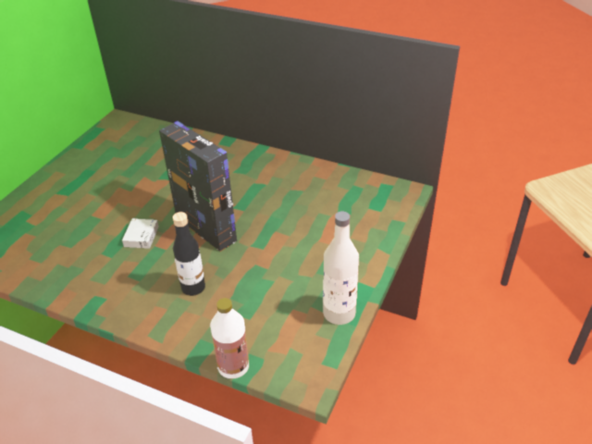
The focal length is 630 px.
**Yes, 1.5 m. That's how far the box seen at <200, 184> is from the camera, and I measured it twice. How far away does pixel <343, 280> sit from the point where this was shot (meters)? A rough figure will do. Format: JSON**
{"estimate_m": 1.3}

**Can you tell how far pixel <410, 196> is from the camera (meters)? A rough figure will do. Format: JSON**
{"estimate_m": 1.8}

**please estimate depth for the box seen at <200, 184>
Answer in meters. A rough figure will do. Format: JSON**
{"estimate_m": 1.5}

